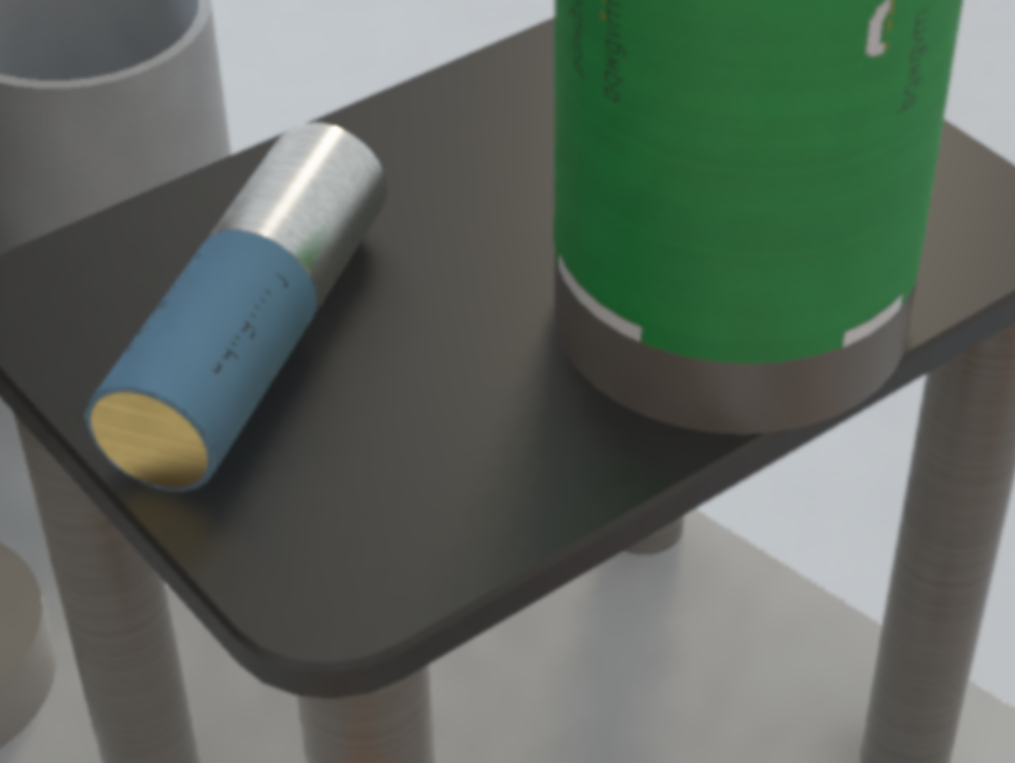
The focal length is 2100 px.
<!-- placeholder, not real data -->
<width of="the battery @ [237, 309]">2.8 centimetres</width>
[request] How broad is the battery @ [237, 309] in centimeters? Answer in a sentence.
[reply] For the battery @ [237, 309], the width is 2 centimetres.
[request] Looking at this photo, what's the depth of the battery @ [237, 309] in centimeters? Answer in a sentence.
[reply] Along the camera's viewing axis, the battery @ [237, 309] is 32.2 centimetres out.
